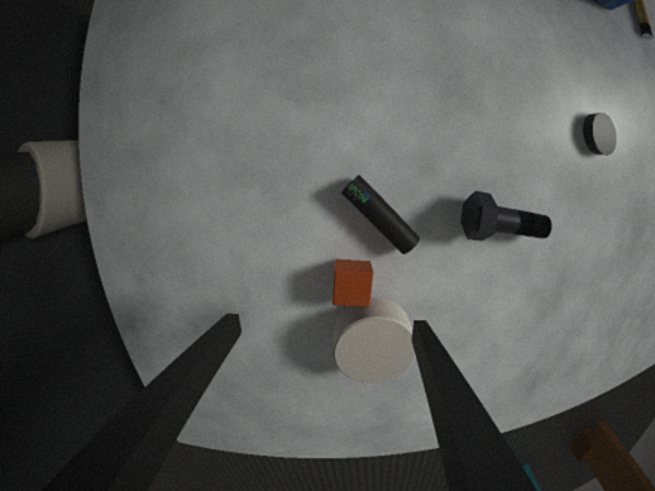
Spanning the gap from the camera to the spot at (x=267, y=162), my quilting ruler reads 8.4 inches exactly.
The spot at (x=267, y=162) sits 8.4 inches from the camera.
